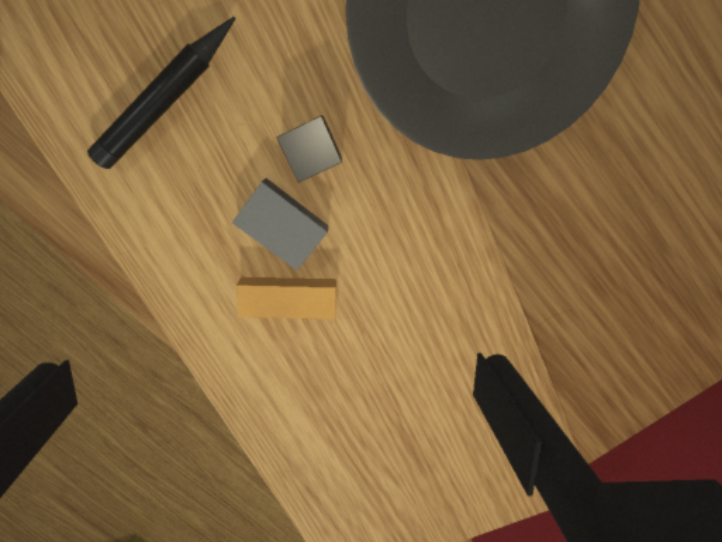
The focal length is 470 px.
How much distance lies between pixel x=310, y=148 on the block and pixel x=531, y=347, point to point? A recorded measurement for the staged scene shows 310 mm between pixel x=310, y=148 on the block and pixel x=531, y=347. 310 mm
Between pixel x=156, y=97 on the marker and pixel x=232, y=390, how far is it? I get 304 mm.
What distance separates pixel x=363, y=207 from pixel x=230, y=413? Straight line: 274 mm.
